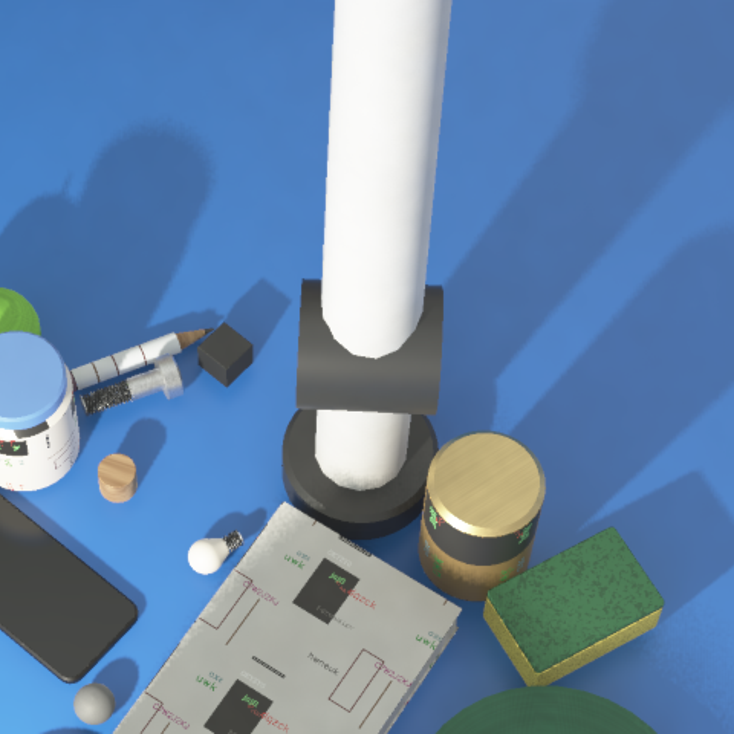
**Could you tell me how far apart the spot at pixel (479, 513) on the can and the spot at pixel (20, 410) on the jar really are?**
Approximately 0.3 metres.

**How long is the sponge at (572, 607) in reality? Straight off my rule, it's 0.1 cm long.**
Roughly 0.1 metres. The 0.1 cm figure must have the wrong number or unit.

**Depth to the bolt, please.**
Approximately 1.67 metres.

